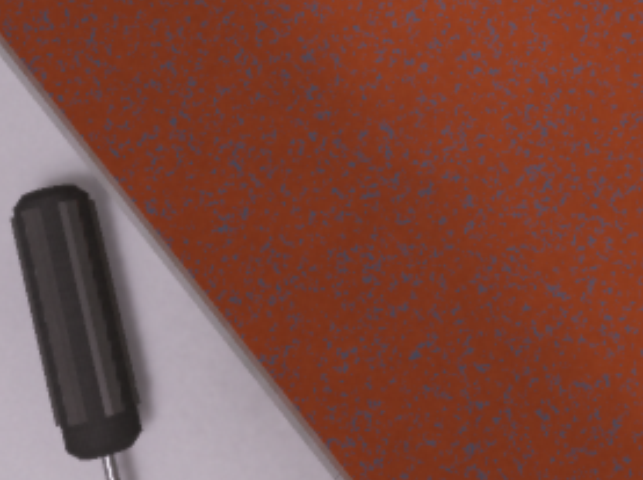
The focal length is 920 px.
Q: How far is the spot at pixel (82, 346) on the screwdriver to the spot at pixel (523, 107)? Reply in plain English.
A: Just about 29.3 in.
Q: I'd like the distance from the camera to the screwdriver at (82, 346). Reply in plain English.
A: Somewhere near 9.3 in.
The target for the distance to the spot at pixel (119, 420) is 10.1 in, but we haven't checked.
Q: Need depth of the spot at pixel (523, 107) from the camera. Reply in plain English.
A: Roughly 36 in from the viewpoint.
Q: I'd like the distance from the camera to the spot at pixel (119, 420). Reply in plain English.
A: 9.4 in from the camera.
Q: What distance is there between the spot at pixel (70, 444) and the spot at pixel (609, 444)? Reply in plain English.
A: Around 30.2 in, point to point.
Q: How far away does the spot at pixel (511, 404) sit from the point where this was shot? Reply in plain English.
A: The spot at pixel (511, 404) sits about 35.5 in away.
